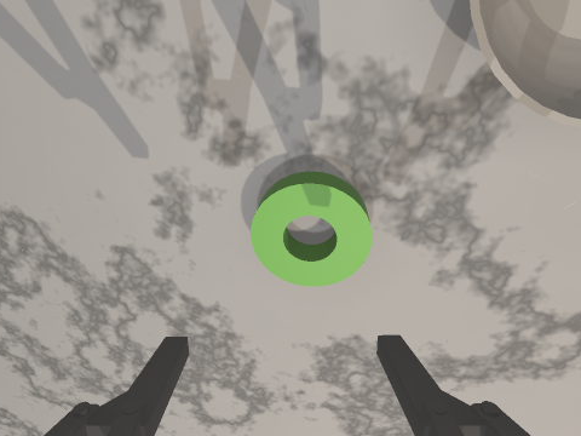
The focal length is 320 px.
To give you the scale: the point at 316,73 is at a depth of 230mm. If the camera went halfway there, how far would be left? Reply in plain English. Going by the figure you gave, it's 115mm.
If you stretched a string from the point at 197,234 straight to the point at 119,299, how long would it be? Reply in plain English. It comes to 144mm.
